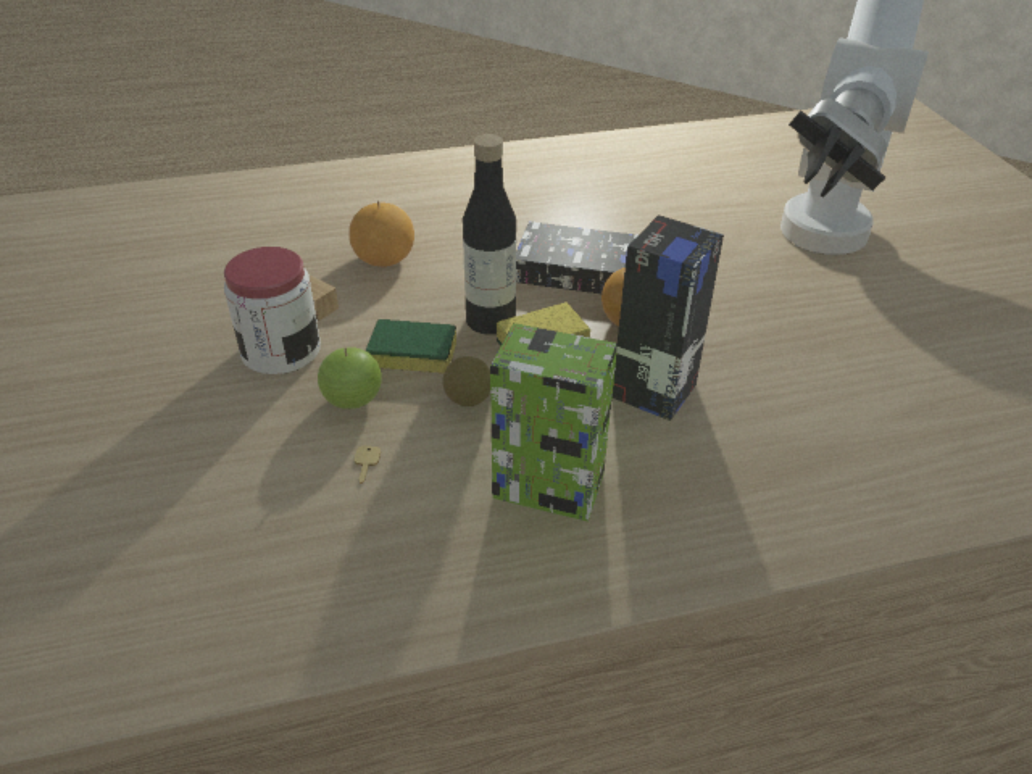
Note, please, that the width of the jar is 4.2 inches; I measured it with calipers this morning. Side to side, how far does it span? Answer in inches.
4.2 inches
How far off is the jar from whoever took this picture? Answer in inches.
46.7 inches
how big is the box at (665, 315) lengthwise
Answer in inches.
10.1 inches
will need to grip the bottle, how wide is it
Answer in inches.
2.8 inches
